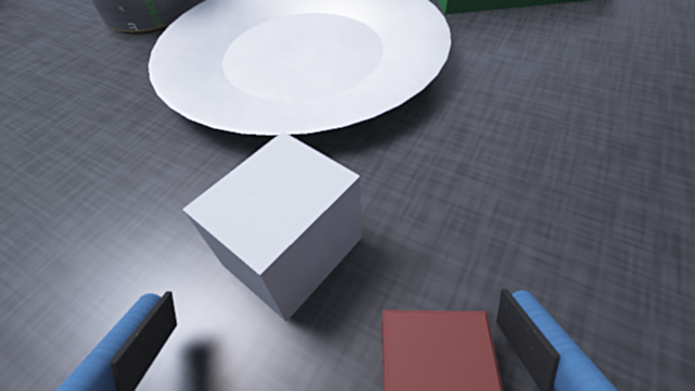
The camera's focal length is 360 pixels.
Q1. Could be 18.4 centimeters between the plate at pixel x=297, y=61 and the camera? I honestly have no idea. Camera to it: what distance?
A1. 22.4 centimeters

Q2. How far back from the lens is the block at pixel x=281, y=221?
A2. 10.8 centimeters

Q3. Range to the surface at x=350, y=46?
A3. 23.1 centimeters

